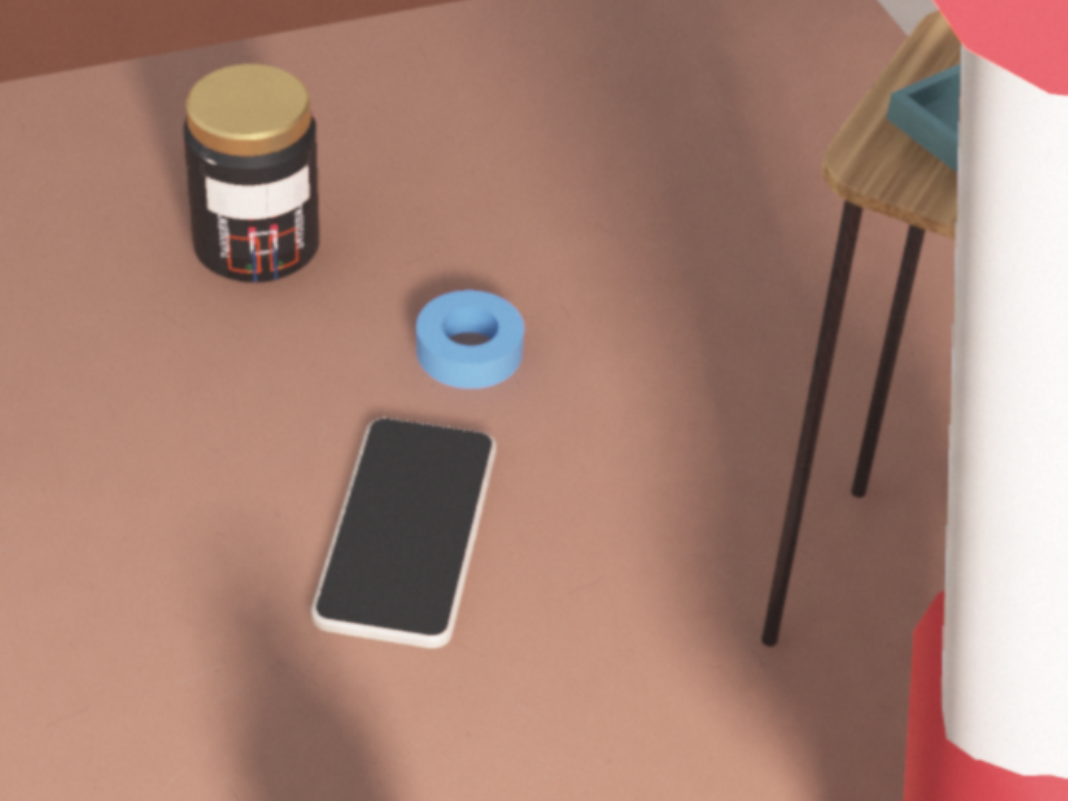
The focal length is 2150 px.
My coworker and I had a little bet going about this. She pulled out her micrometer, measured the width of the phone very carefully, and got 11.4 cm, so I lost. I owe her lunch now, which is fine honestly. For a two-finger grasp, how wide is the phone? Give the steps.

Physical size ~ 11.4 cm (from the question)
There's nothing to calculate: the width is 11.4 cm.
